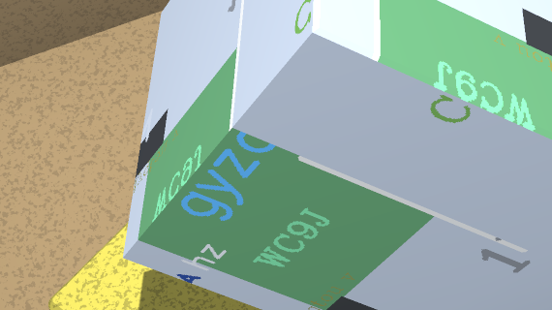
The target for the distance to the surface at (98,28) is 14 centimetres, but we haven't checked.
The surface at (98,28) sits 50.9 centimetres from the camera.
